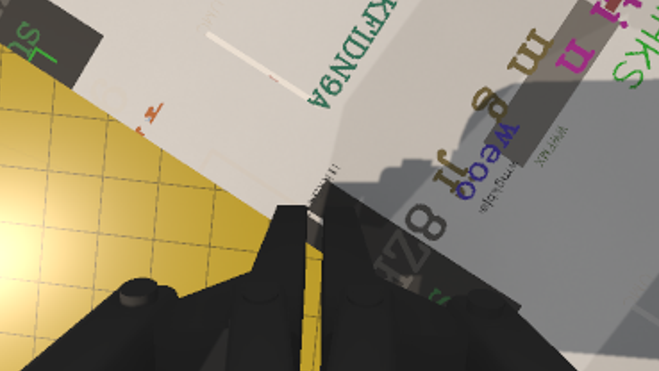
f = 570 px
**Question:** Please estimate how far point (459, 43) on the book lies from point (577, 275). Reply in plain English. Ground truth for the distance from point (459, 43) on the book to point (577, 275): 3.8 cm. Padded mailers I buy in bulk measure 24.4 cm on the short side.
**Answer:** The answer is 3.8 cm.

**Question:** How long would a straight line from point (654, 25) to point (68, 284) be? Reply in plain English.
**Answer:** Straight line: 11 cm.

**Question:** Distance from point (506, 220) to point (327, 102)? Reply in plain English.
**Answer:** Straight line: 3.1 cm.

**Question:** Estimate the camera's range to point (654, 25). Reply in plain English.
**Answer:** Depth: 8 cm.

